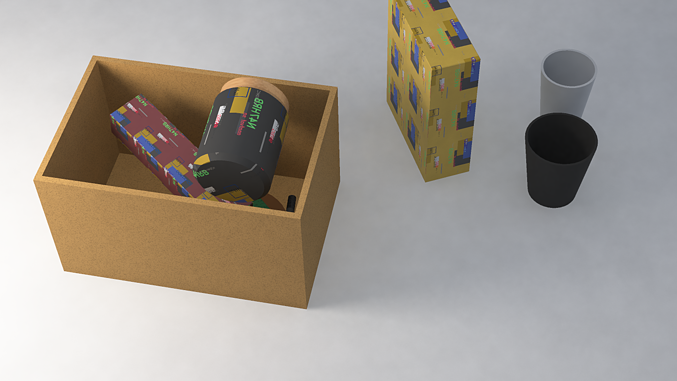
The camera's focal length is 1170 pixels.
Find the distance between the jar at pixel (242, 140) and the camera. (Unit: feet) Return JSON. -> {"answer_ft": 4.2}
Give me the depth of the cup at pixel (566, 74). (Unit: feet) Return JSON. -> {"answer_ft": 5}
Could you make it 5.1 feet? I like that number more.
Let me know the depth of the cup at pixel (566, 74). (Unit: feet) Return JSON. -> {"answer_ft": 5}
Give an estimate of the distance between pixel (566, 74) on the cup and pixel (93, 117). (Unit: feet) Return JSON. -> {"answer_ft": 2}
